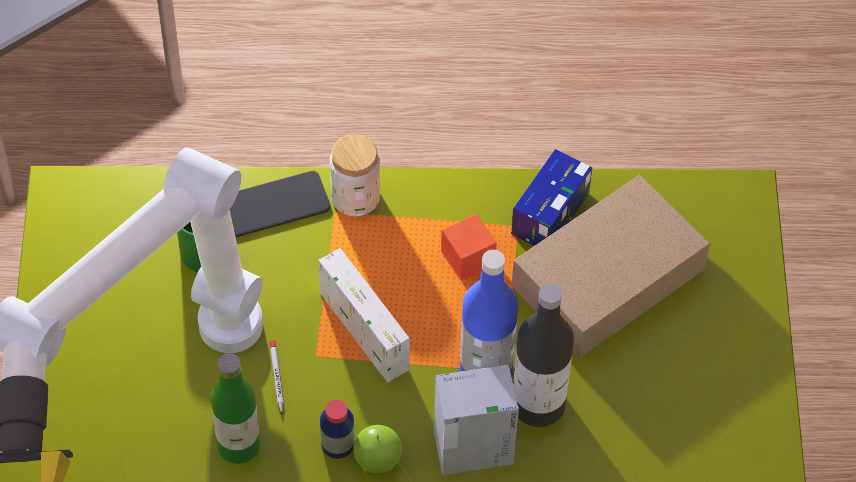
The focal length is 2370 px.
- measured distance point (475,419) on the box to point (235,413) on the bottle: 1.1 ft
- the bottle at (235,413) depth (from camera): 10.4 ft
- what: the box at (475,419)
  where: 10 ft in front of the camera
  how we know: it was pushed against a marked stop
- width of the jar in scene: 0.2 ft
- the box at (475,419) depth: 10 ft
